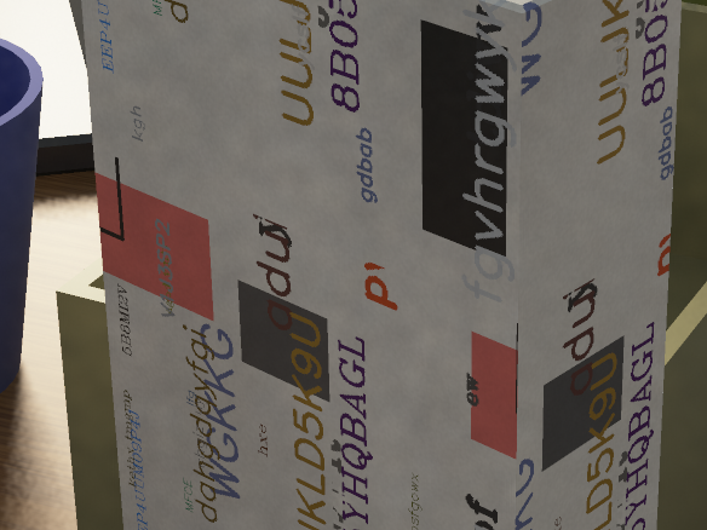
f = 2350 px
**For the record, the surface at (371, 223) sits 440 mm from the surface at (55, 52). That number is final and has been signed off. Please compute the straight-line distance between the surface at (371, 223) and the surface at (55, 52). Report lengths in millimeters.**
440 mm

